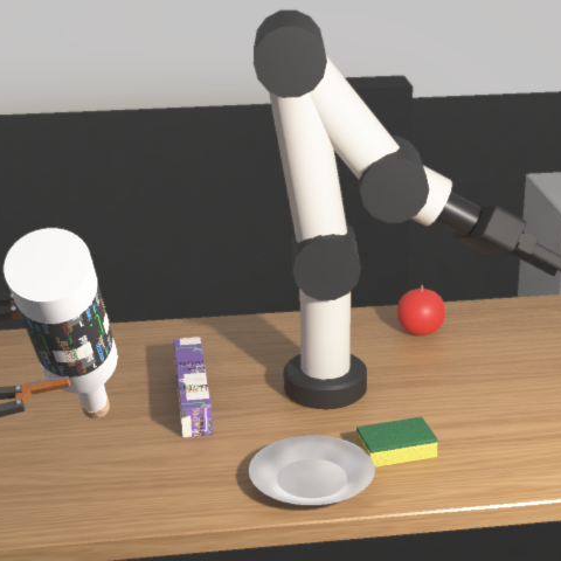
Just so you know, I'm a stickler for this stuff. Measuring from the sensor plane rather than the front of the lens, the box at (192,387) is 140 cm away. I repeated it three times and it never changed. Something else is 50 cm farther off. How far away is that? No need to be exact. 190 cm
